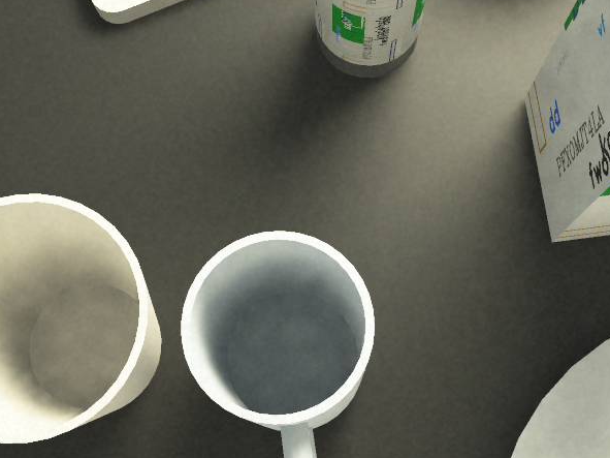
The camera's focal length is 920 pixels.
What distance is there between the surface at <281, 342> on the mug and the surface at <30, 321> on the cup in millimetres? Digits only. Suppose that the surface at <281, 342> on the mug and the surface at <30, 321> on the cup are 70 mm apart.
70
